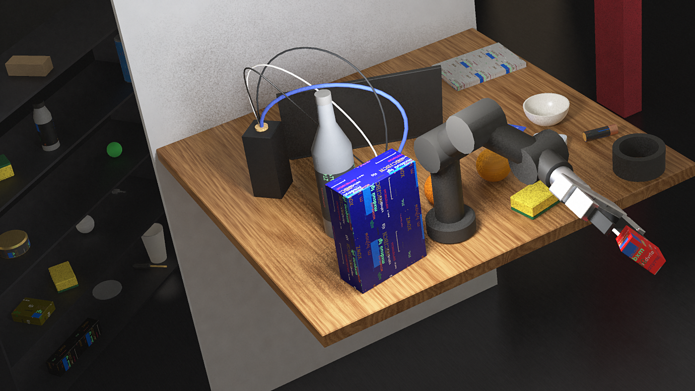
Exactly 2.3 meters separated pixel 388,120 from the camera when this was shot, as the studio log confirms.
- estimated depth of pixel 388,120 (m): 2.3
